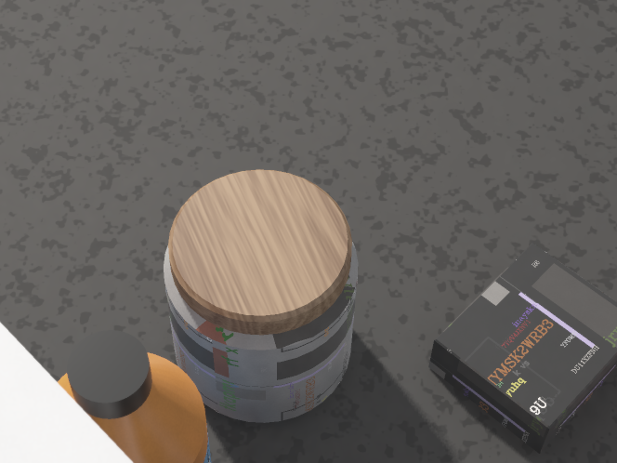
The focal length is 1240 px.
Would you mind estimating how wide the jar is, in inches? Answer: I'd put it at 3.3 inches.
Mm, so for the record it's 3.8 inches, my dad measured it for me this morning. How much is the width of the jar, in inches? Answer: 3.8 inches wide.
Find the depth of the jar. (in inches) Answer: The camera is 23.9 inches from the jar.
